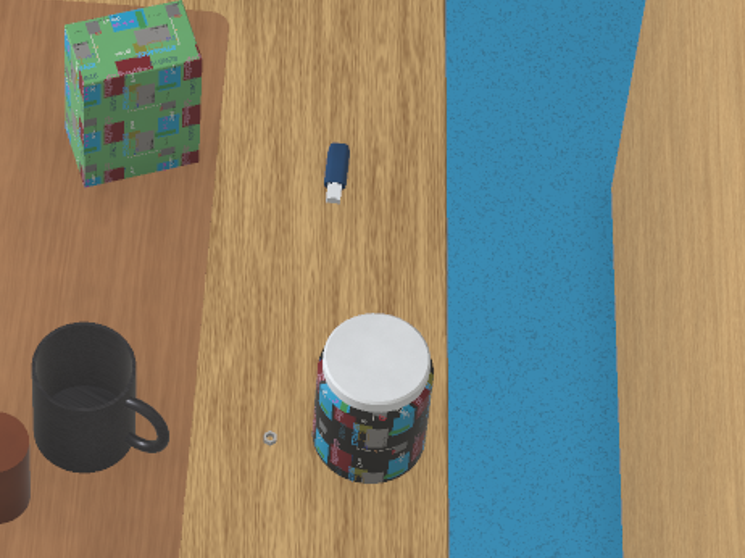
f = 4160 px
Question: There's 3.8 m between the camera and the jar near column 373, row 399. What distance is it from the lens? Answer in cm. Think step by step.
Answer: Depth = 380.0 cm (as stated)
There's nothing to calculate: the depth is 380.0 cm.
